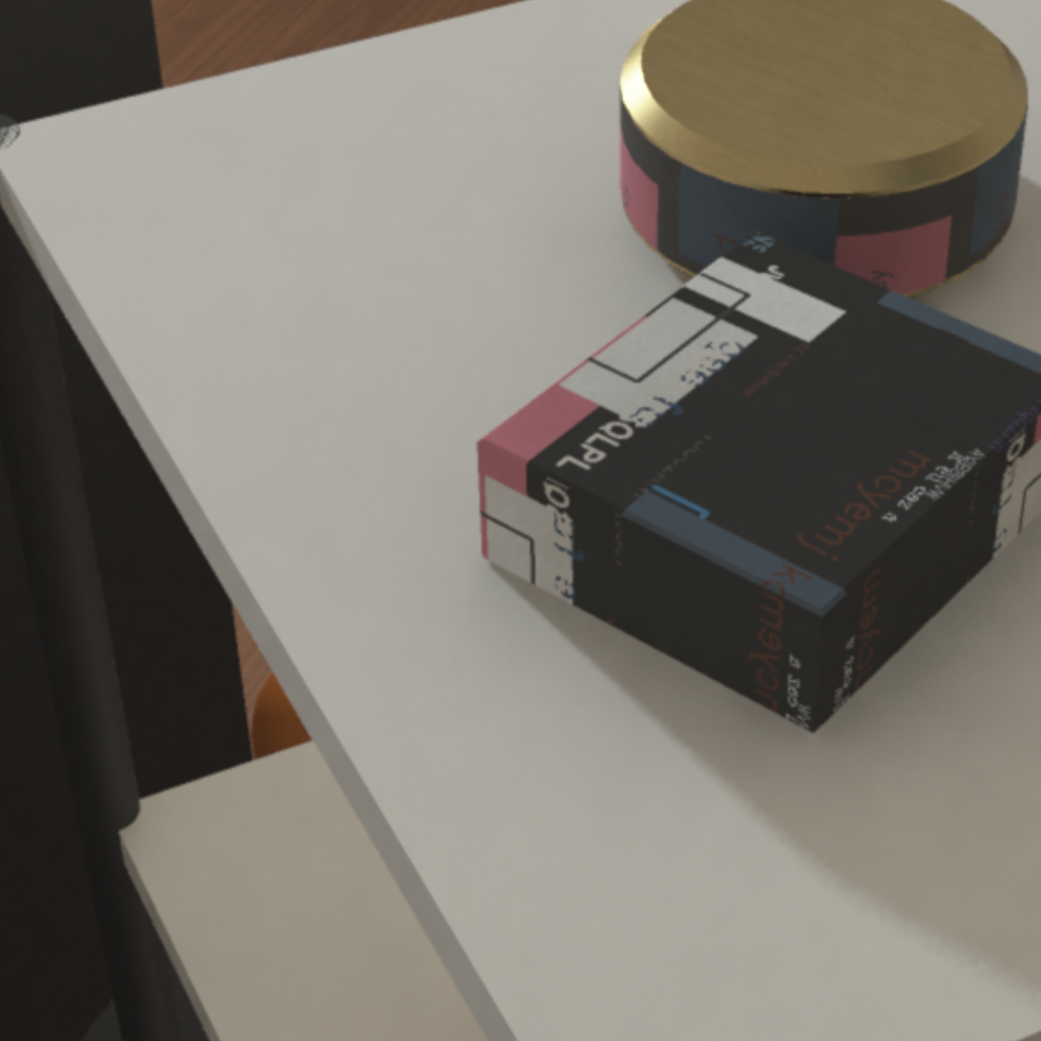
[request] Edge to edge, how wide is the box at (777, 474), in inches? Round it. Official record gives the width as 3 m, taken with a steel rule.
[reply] I think there's been a mix-up: it looks like 3 in, not 3 m.
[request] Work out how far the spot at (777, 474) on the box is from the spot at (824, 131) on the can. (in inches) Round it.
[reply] around 4 in
